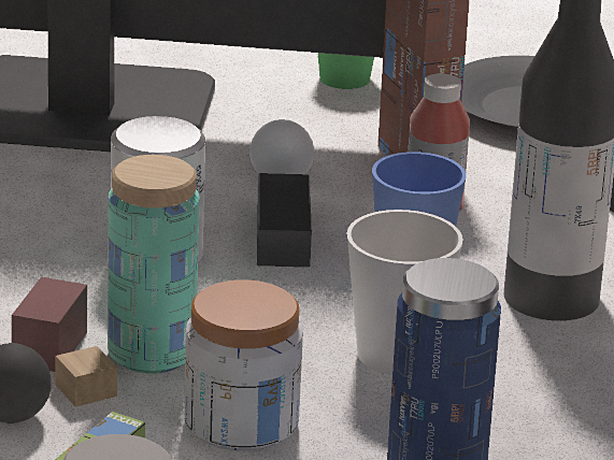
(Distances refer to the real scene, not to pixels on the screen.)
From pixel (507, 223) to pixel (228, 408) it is 0.4 m.
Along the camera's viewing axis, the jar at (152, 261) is 1.8 m out.
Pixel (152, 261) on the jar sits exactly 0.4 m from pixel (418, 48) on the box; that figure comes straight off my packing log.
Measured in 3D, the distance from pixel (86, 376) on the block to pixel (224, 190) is 0.4 m.
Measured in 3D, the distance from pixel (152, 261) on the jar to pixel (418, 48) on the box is 0.4 m.
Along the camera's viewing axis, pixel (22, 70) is 2.3 m out.
